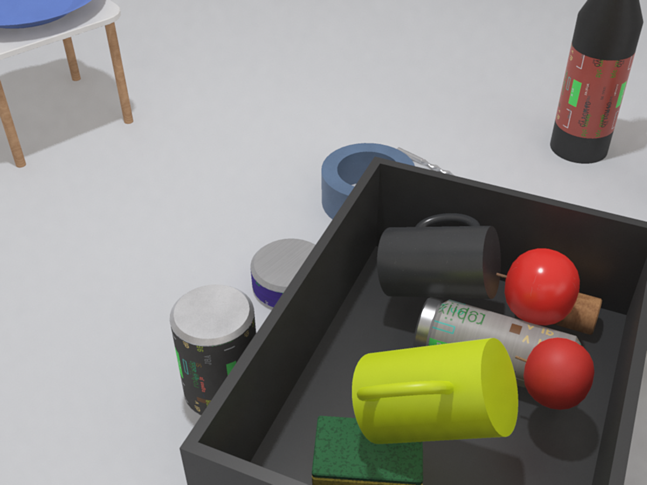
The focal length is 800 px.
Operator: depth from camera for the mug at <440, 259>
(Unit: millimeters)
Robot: 757
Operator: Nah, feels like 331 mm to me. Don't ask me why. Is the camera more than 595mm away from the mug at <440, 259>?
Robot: yes
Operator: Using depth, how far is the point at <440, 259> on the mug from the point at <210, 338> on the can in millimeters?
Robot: 233
